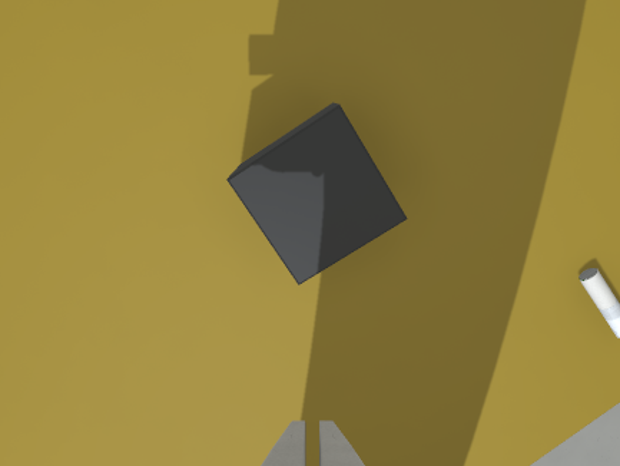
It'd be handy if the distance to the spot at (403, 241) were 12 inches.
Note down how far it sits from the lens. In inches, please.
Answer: 11.9 inches
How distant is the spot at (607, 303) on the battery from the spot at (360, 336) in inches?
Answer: 5.3 inches
